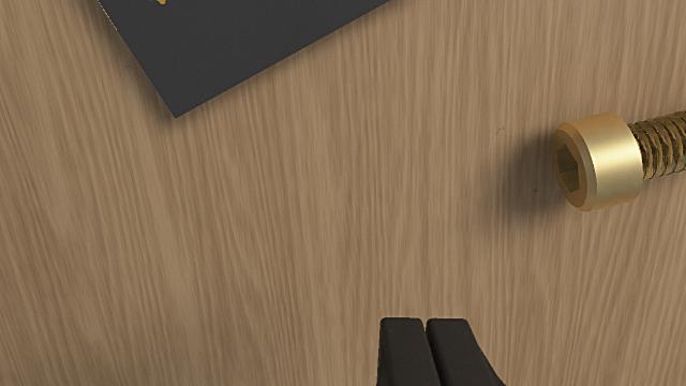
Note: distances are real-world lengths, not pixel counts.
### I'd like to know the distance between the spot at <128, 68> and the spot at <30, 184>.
about 5.9 cm

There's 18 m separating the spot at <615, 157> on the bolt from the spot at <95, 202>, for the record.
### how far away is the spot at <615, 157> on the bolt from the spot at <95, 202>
About 17.9 cm, going by the photo. Is 18 m a typo?

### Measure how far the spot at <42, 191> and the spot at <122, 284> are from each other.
about 4.6 cm

